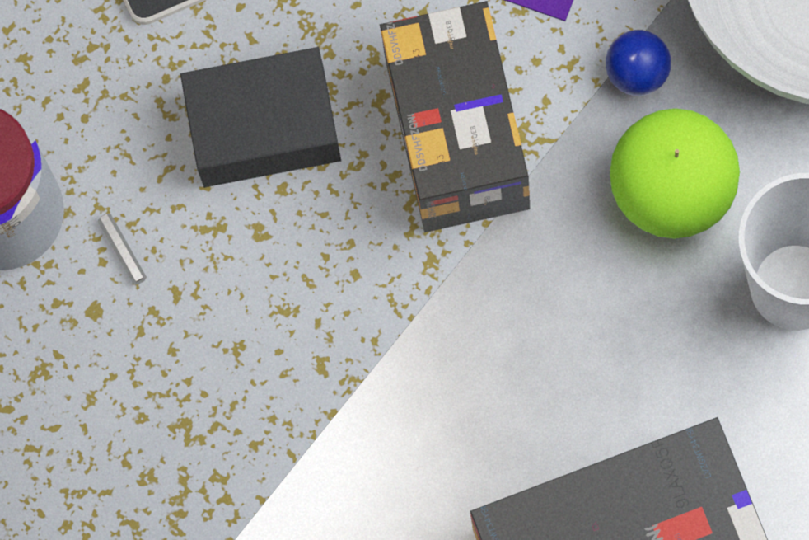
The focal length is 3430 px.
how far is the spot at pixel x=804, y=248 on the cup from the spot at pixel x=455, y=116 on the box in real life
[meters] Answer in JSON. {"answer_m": 0.23}
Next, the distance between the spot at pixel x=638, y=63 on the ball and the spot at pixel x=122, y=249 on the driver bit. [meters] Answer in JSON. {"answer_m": 0.33}
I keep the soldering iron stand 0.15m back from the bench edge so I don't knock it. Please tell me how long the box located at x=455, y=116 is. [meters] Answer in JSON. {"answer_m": 0.13}
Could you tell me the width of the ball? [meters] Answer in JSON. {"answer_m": 0.04}
